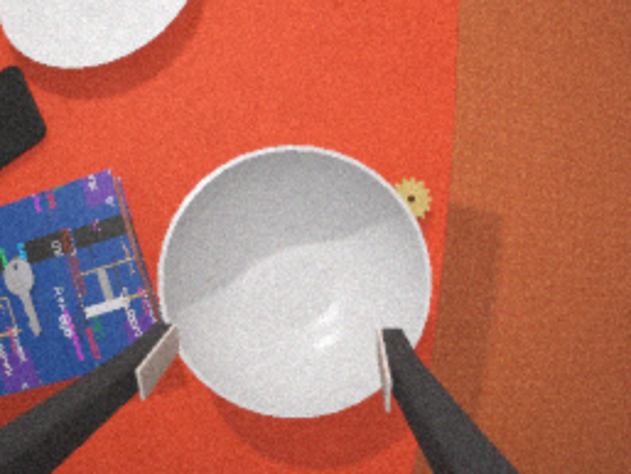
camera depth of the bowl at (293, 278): 13.5 inches
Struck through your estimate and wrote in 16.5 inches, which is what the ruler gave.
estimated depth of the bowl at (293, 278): 16.5 inches
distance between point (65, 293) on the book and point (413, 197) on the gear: 12.5 inches
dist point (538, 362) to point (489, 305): 12.6 inches
